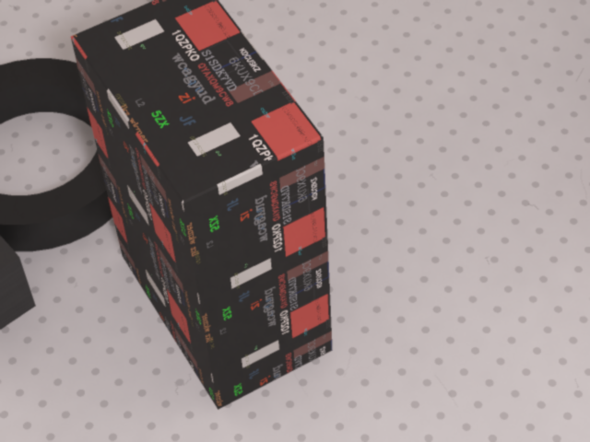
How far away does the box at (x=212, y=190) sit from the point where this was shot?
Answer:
60.2 centimetres
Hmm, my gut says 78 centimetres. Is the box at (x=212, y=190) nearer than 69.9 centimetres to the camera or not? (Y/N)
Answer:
Y
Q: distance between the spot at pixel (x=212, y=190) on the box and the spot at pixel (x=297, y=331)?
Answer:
13.7 centimetres
